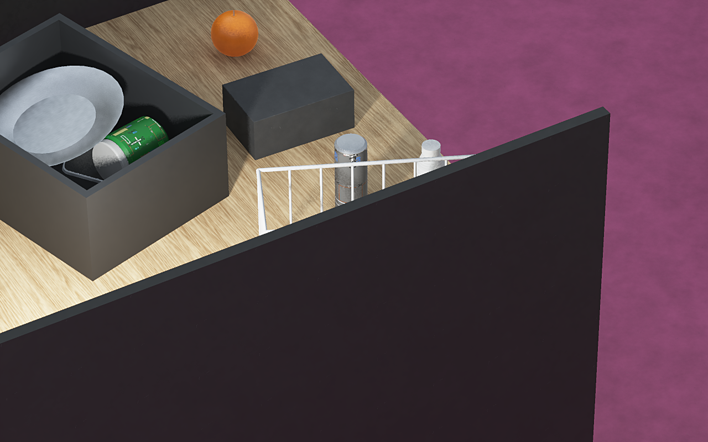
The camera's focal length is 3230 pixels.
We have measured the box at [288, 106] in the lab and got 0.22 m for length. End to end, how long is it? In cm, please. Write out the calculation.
Real size ≈ 22.0 cm (your figure)
Answer: 22.0 cm
